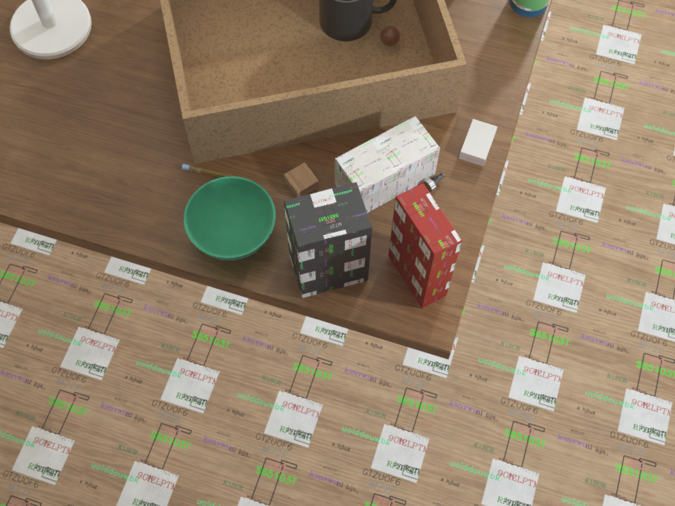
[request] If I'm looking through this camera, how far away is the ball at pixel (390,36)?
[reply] Approx. 144 cm
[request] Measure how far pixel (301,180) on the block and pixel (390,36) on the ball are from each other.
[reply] Approx. 28 cm
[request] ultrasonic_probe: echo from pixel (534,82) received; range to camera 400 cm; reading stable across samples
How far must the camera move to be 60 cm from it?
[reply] 340 cm
